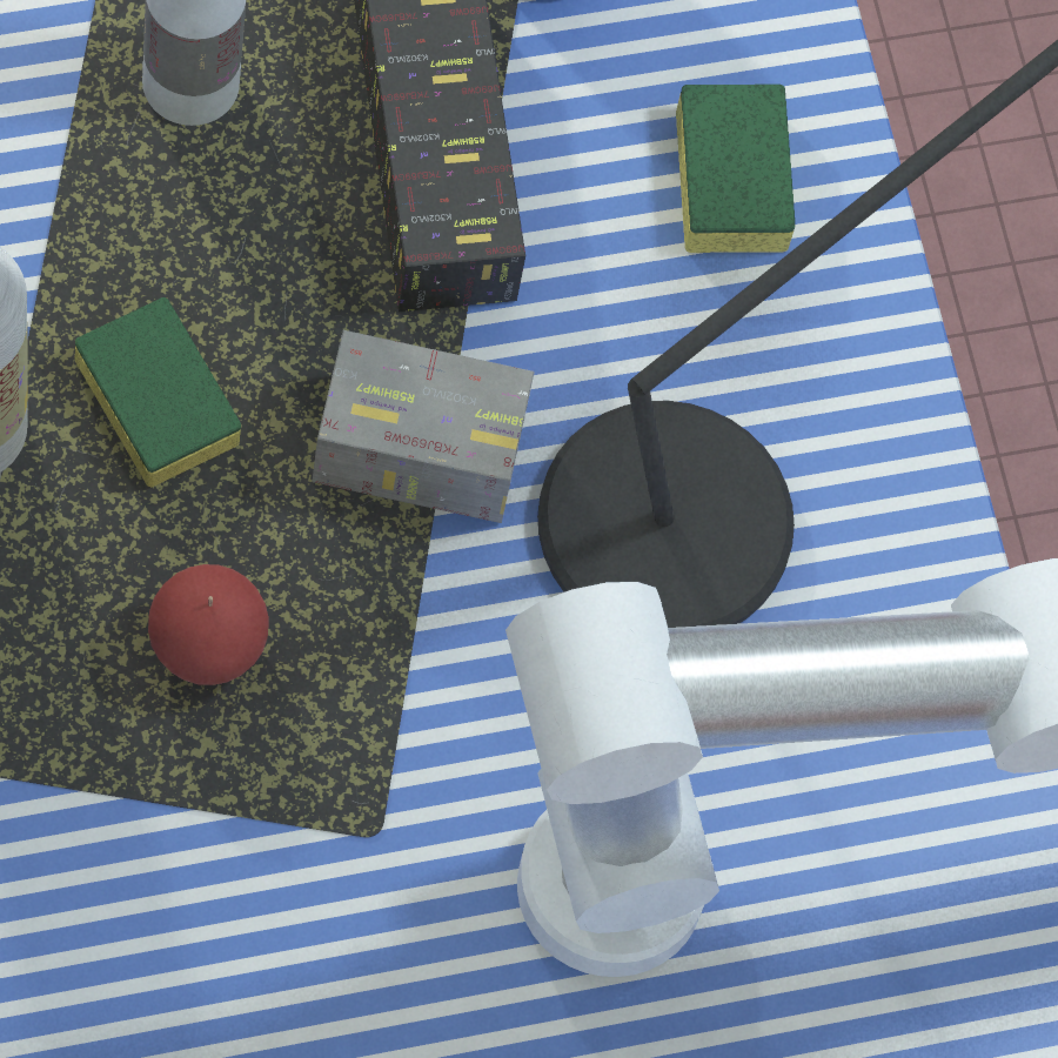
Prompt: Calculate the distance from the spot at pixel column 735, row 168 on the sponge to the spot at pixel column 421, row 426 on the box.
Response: 0.28 metres

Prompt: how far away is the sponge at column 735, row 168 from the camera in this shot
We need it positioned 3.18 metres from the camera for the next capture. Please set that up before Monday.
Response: 3.24 metres

